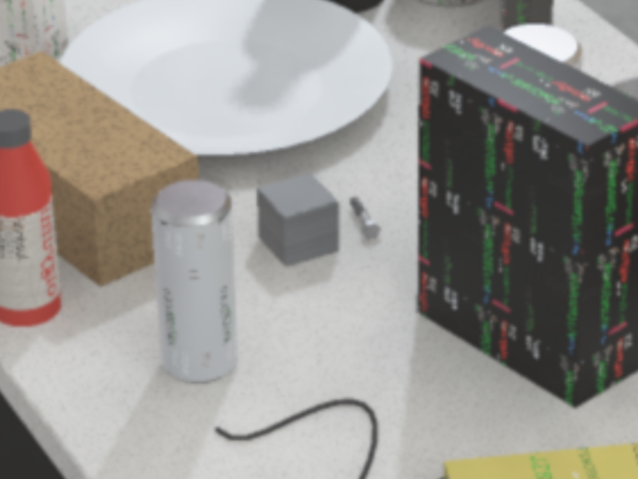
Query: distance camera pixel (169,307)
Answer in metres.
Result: 1.81
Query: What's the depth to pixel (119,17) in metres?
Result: 2.22
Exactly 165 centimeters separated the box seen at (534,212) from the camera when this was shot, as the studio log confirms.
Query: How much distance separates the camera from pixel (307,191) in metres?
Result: 1.83
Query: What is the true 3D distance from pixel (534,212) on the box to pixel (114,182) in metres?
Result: 0.3
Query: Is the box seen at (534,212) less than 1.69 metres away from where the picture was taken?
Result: yes
